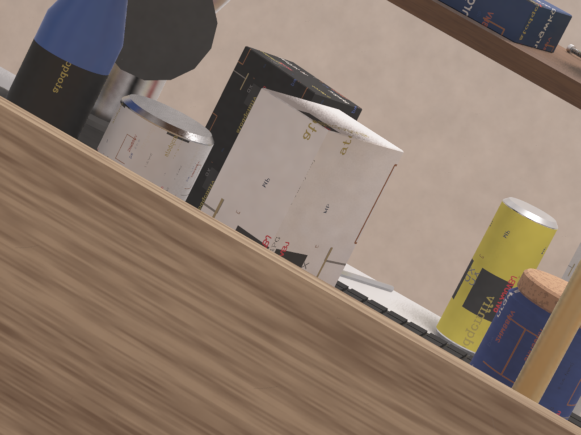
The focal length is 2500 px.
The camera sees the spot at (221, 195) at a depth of 177 centimetres.
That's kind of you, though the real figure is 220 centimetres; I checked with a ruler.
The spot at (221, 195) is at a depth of 220 centimetres.
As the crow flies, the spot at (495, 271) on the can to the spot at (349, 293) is 17 centimetres.
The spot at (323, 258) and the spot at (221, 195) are 11 centimetres apart.
